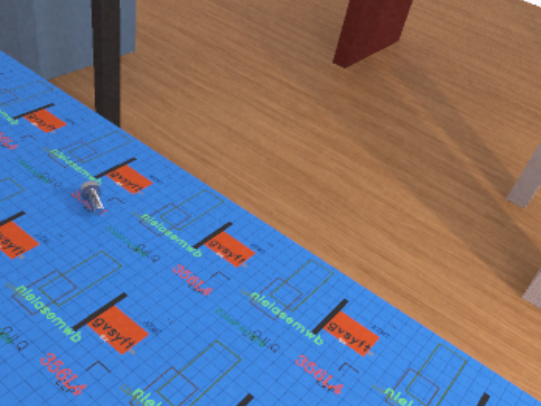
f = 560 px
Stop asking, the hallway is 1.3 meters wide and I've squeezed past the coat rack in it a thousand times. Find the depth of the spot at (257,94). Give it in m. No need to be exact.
2.5
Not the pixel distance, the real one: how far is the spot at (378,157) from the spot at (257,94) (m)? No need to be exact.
0.6
